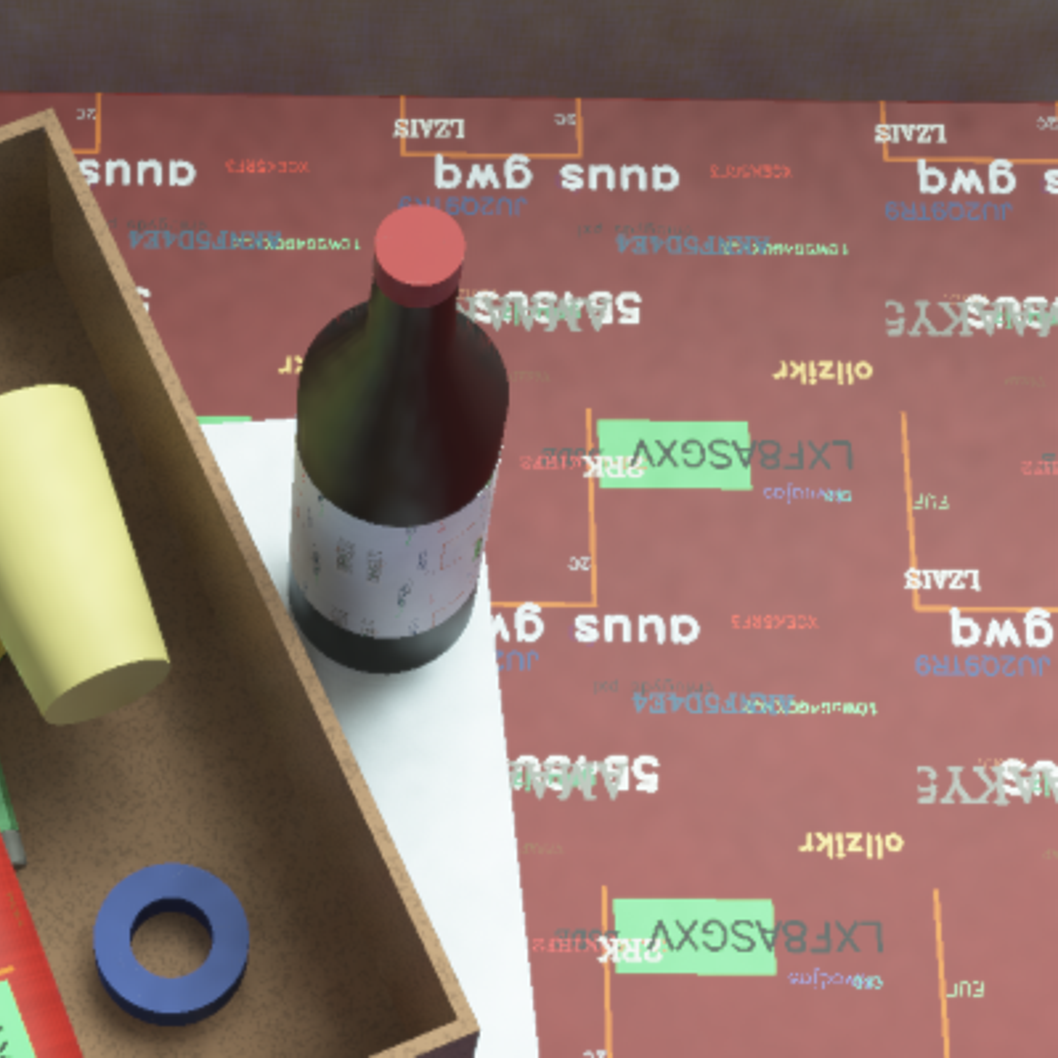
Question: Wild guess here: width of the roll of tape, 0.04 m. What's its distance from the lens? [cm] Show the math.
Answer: True size ≈ 5.7 cm
Edge pixels: (96, 945), (247, 945)
Apparent size = 247 − 96 = 151 px
Focal length ≈ 3960 px
Depth = focal length × true size ÷ apparent size = 3960 × 5.7 ÷ 151 = 149.5 cm
